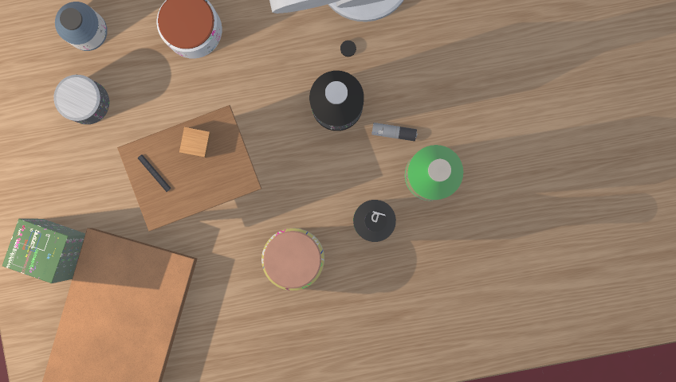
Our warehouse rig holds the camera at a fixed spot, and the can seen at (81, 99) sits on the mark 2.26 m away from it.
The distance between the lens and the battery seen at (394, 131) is 2.34 m.
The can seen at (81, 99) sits 2.26 m from the camera.
